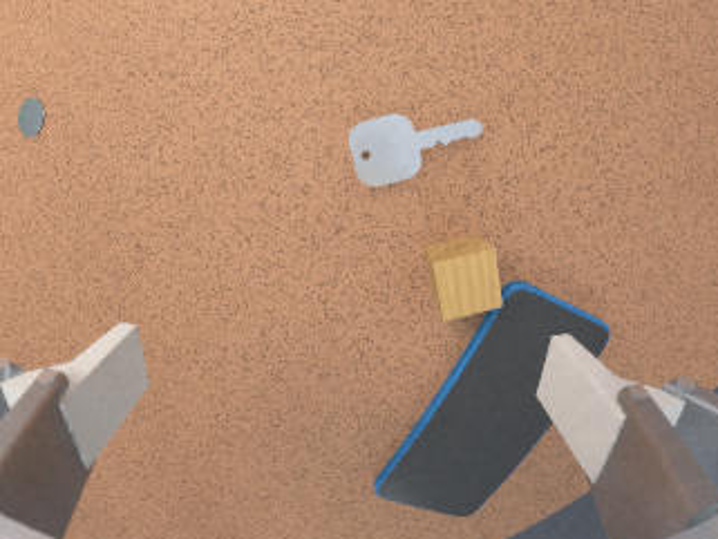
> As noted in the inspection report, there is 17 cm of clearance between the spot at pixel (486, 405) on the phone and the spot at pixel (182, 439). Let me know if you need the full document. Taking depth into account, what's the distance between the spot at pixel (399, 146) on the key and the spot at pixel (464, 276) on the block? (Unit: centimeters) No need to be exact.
6 cm
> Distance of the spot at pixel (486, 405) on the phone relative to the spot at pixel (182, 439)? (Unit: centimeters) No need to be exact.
17 cm
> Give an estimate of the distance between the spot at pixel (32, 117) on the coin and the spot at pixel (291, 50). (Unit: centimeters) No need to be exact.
14 cm
